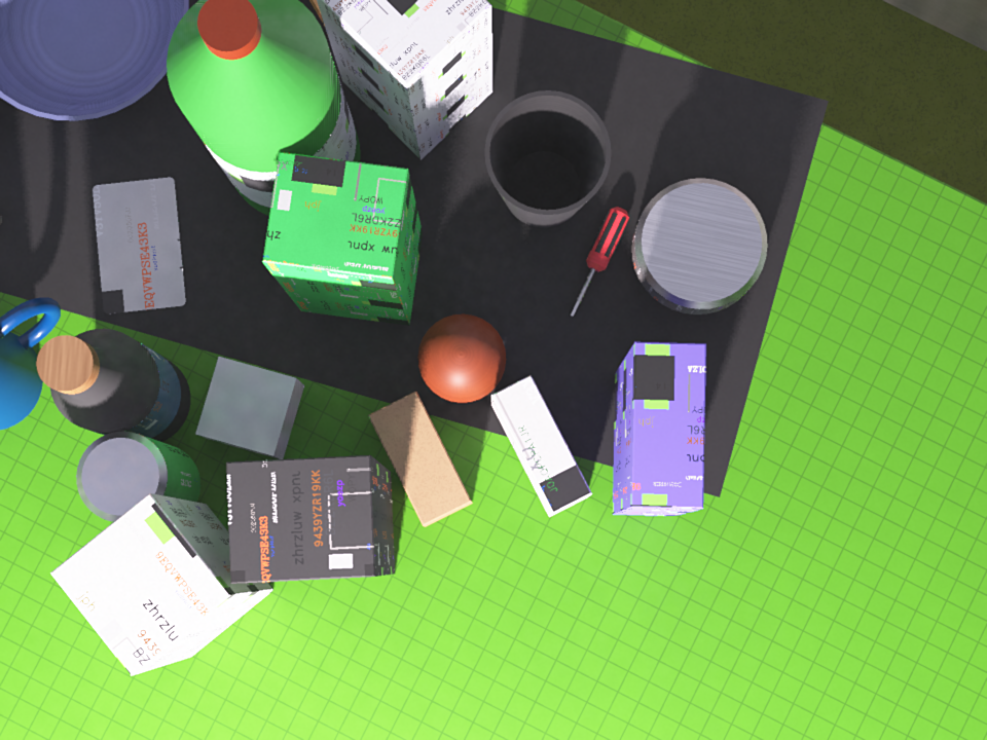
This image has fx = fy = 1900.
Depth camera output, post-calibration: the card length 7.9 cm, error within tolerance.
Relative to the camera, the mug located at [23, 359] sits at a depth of 109.3 cm.
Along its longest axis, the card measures 7.9 cm.
